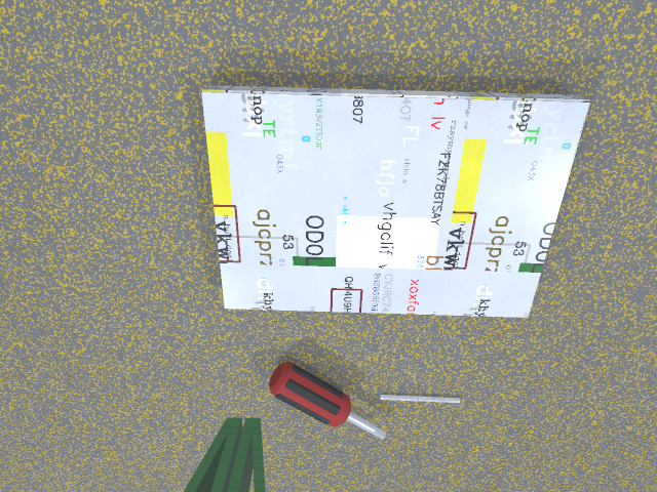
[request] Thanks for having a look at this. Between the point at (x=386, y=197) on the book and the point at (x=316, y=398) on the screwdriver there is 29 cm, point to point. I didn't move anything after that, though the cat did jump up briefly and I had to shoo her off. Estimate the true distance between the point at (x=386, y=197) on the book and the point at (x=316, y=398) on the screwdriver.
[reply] I get 29 cm.
